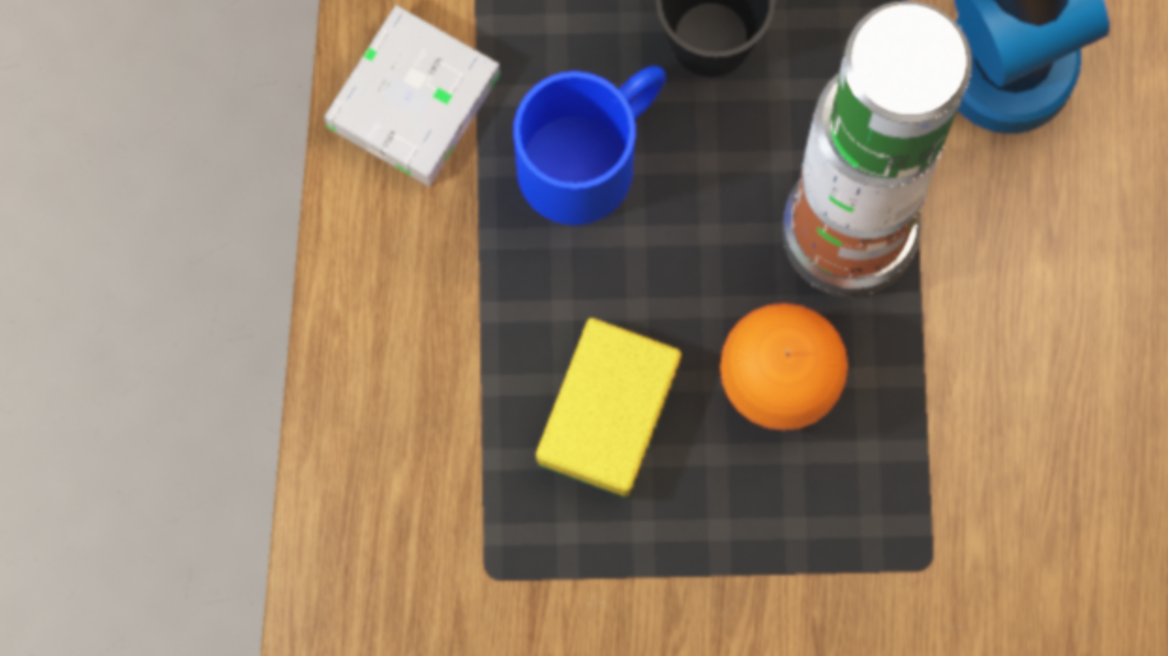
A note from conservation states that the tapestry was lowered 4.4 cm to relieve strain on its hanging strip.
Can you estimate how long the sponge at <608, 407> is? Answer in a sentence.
The overall length of the sponge at <608, 407> works out to 10 cm.
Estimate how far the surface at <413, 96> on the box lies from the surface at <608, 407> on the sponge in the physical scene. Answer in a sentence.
The straight-line distance between the surface at <608, 407> on the sponge and the surface at <413, 96> on the box is 23 cm.
